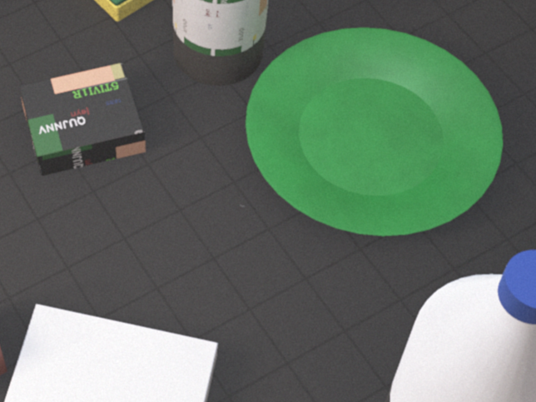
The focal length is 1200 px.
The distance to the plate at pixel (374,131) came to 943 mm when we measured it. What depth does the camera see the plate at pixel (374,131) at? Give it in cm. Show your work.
Distance = 94.3 cm (given)
There's nothing to calculate: the depth is 94.3 cm.
